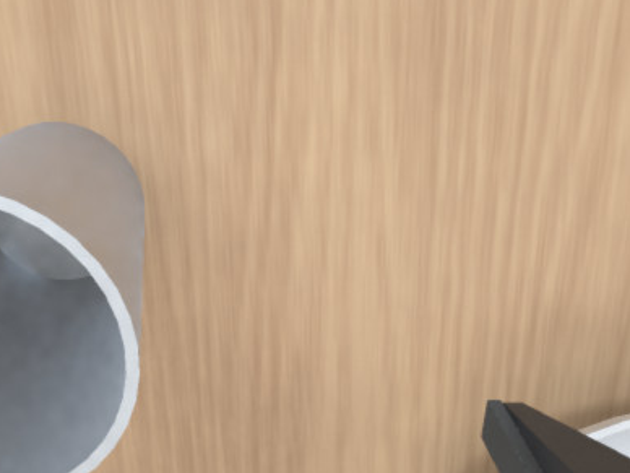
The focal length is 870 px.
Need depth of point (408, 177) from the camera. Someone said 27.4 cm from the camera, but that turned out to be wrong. 29.2 cm
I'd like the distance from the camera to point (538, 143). 29 cm
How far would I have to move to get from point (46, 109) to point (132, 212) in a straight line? 5.8 cm
